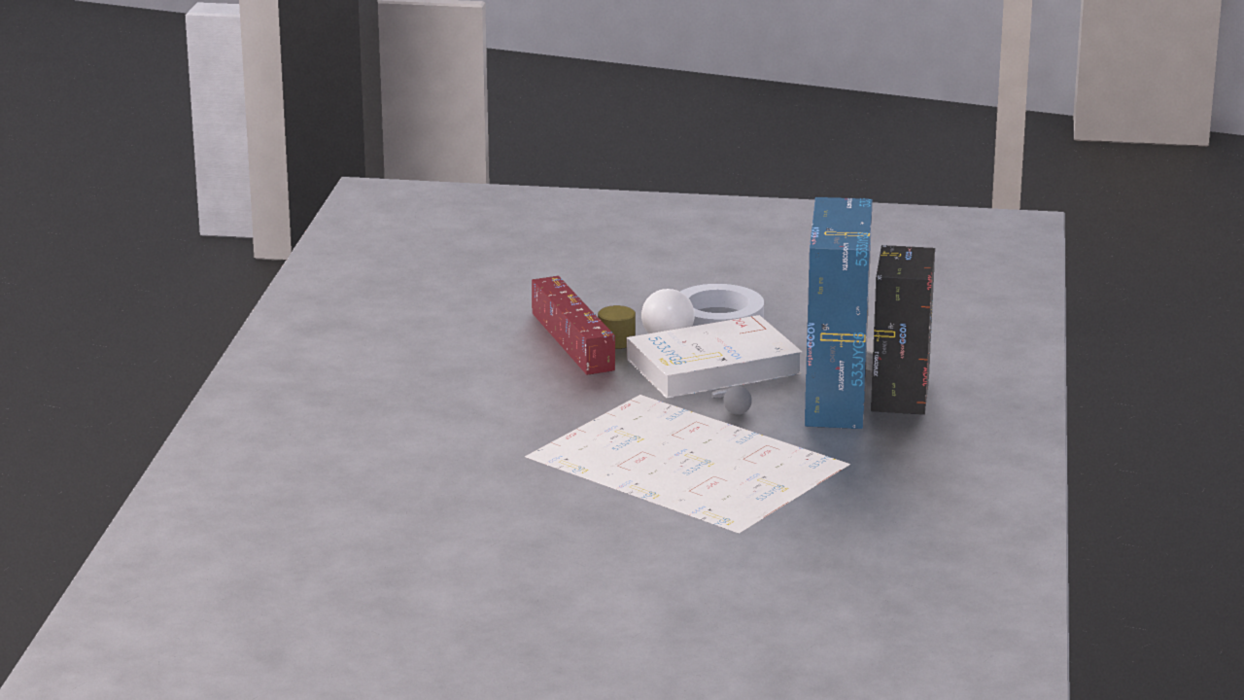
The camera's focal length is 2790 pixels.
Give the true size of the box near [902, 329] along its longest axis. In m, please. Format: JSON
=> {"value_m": 0.19}
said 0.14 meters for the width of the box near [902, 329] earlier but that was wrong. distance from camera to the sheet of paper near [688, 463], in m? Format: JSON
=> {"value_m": 3.11}
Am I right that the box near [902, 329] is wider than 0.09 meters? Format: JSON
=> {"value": false}
